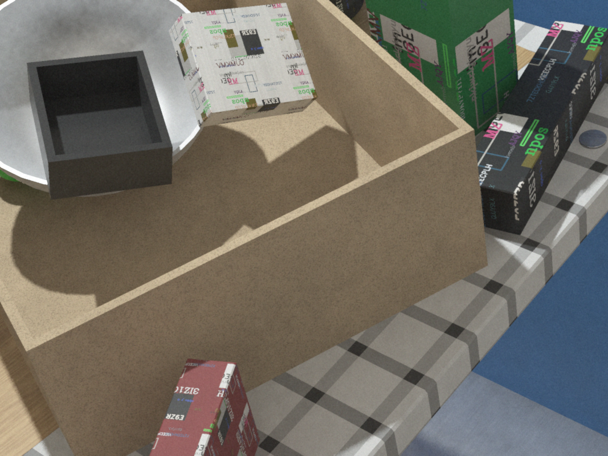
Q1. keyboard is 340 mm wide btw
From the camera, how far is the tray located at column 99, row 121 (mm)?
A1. 939 mm.

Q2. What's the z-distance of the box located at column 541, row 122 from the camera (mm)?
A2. 932 mm.

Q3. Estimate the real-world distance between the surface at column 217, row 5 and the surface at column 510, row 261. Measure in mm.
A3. 401 mm.

